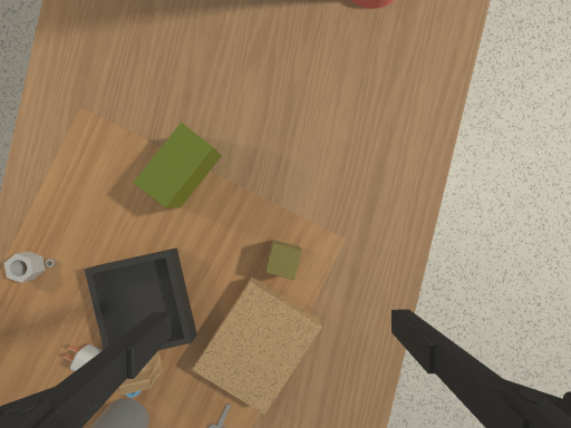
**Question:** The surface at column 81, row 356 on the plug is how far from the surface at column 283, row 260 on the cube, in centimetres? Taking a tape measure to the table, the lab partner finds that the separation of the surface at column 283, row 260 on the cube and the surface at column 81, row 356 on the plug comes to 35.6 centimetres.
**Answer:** 35.6

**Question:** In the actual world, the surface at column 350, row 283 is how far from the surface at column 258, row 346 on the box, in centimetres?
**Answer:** 18.7

